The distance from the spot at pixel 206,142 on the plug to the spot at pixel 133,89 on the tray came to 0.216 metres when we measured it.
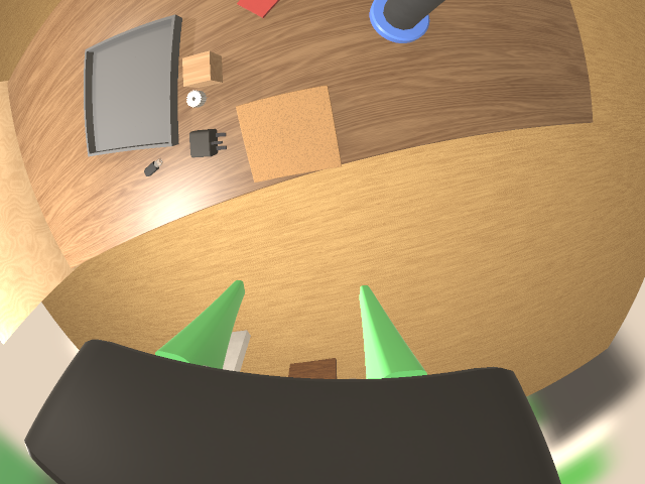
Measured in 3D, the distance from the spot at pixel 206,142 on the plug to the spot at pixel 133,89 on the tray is 0.216 metres.
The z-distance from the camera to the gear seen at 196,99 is 0.339 metres.
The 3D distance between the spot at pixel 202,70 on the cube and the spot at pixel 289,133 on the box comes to 0.177 metres.
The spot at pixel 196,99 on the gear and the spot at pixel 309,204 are 1.116 metres apart.
